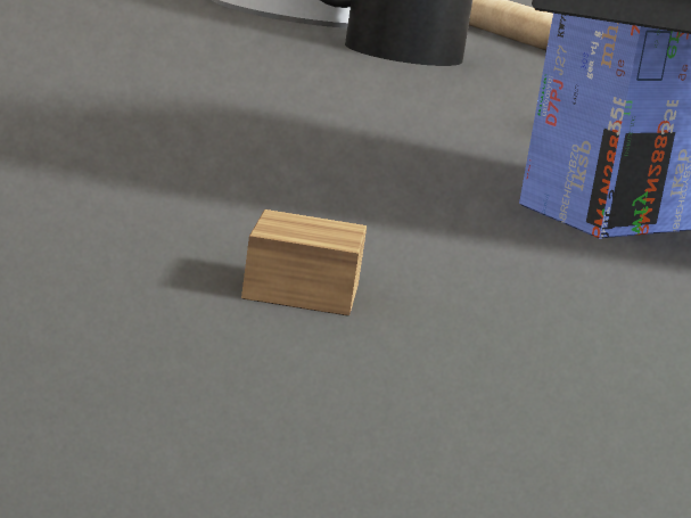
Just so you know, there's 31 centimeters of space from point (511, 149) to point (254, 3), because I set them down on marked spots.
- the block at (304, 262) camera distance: 39 centimeters
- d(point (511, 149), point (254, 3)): 31 centimeters
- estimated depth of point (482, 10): 96 centimeters
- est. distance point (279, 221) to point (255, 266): 2 centimeters
